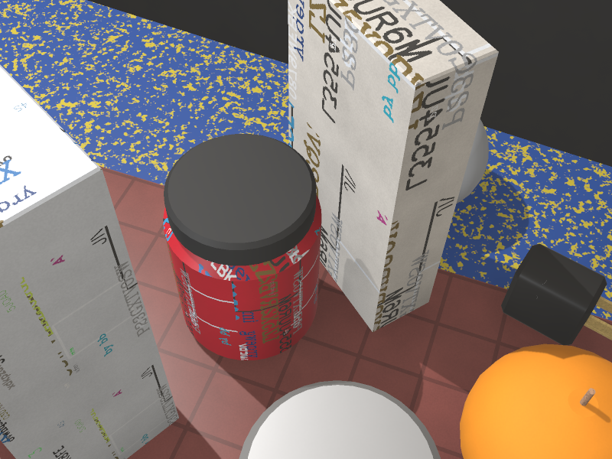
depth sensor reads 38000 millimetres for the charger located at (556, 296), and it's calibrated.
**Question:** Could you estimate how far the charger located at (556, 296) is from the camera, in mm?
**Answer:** Roughly 348 millimetres. The 38000 millimetres figure must have the wrong number or unit.

